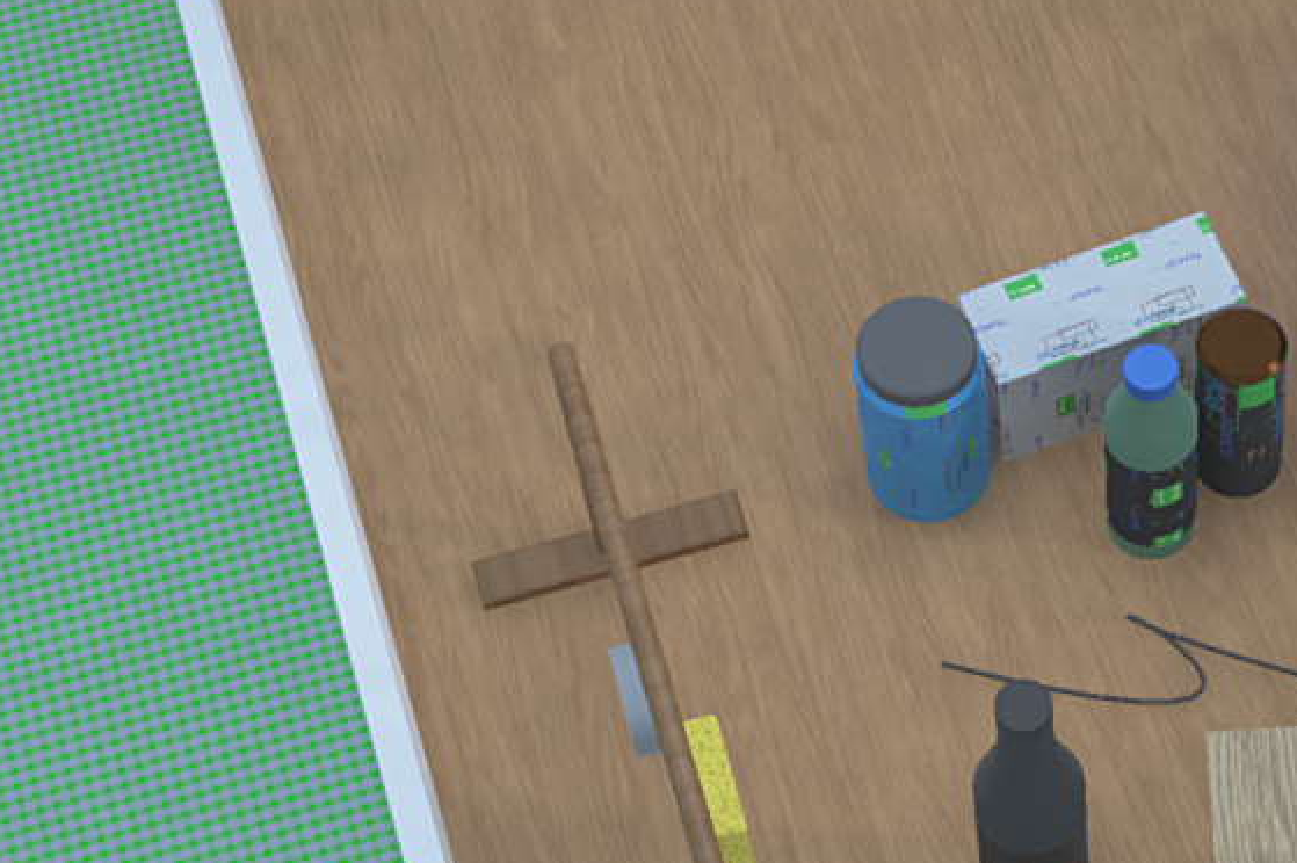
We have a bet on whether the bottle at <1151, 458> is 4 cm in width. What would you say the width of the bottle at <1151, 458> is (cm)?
5

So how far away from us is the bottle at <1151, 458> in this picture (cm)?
212

